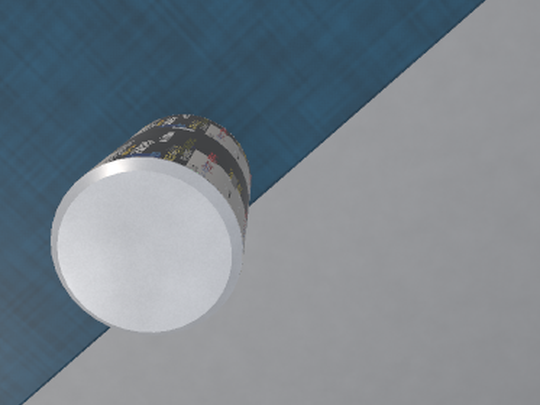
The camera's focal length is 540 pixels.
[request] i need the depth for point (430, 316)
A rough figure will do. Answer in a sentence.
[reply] That's 55 inches.
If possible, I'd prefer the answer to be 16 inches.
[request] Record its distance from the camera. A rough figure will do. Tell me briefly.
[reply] Roughly 55 inches.
